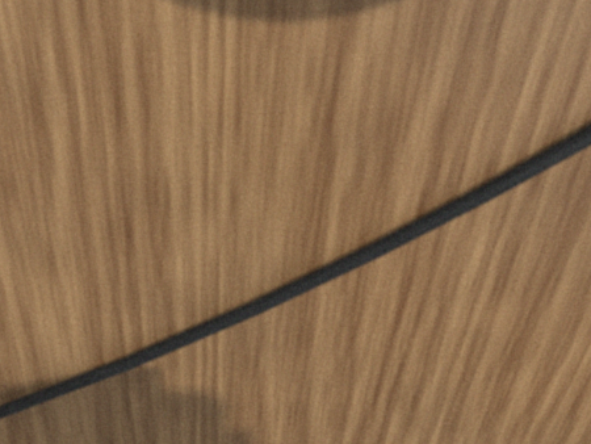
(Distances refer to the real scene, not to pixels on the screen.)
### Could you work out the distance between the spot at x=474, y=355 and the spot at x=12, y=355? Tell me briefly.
About 13.1 cm apart.

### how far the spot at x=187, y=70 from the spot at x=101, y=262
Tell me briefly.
approx 5.6 cm

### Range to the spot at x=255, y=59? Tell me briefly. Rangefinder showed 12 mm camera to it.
12 mm can't be right. It looks like about 12.4 cm.

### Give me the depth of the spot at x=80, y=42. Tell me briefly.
Its depth is about 12 cm.

